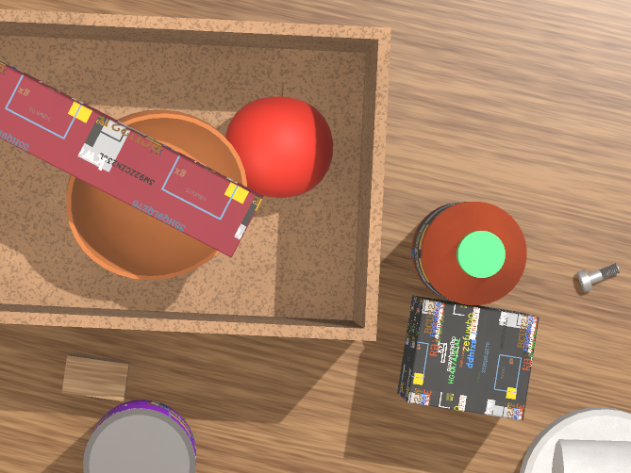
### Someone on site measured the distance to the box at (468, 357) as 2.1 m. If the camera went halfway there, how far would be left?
1.05 m

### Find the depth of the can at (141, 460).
2.1 m

